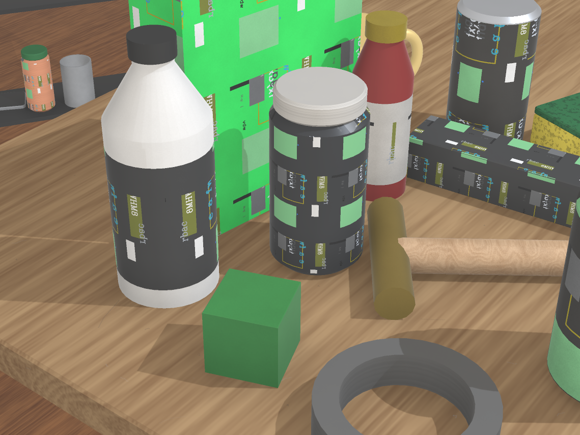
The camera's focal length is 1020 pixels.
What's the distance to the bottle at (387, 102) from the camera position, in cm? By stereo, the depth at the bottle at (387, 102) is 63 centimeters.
63 centimeters.
